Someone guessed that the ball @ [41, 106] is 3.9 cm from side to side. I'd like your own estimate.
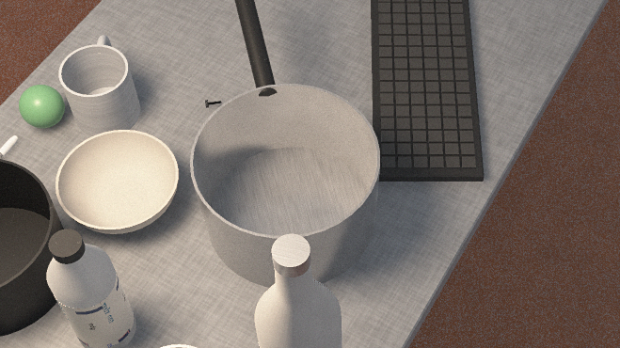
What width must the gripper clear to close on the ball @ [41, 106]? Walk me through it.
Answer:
Distance ≈ 115.5 cm
Edge pixels: (19, 106), (64, 106)
Span in pixels = 64 - 19 = 45 px
Focal length ≈ 980 px
Actual span = distance × span in pixels / focal length = 115.5 × 45 / 980 = 5.3 cm
